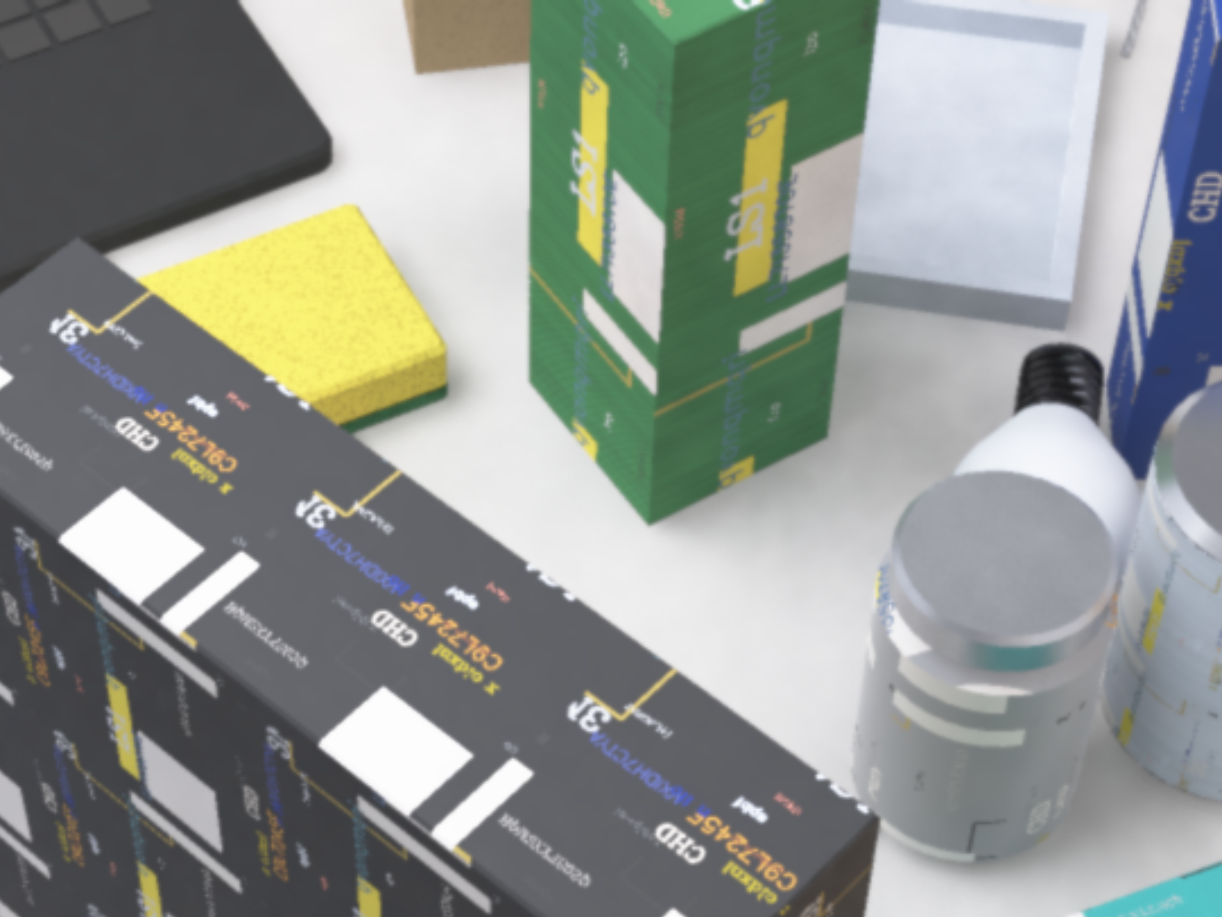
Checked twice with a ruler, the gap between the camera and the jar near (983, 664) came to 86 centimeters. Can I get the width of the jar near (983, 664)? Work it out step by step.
Distance from the camera = 86.0 cm (from the question)
Opposite edges: (866, 642), (1097, 688)
Size in the image = sqrt((1097 - 866)^2 + (688 - 642)^2) = 236 px
Focal length: about 3240 px
Actual size = distance from the camera * size in the image / focal length = 86.0 * 236 / 3240 = 6.3 cm
